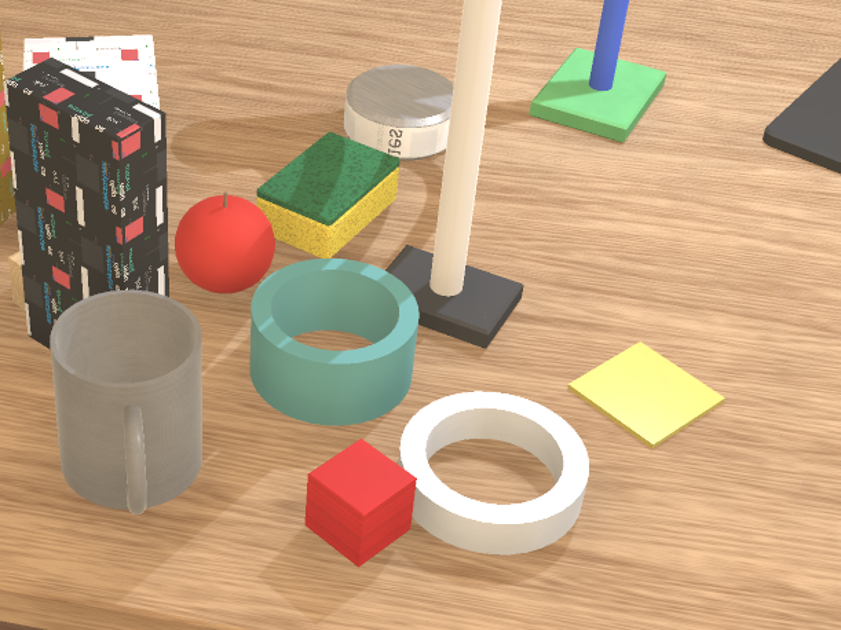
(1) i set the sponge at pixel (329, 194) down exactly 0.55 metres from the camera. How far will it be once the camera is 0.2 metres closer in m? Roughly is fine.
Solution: 0.35
